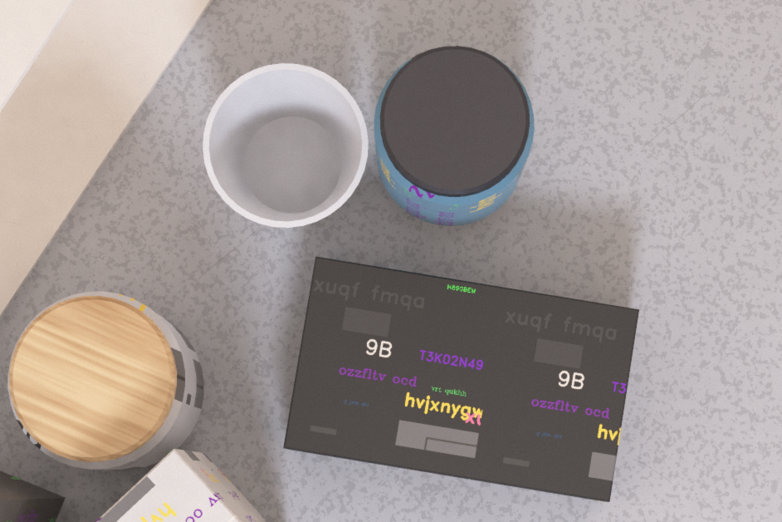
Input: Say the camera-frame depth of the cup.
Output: Its depth is about 132.2 cm.
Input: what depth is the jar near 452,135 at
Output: Close to 119.9 cm.
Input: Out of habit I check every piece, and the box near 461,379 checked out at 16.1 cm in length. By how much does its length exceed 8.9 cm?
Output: That comes to 7.2 cm.
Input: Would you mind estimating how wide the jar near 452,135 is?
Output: 7.6 cm
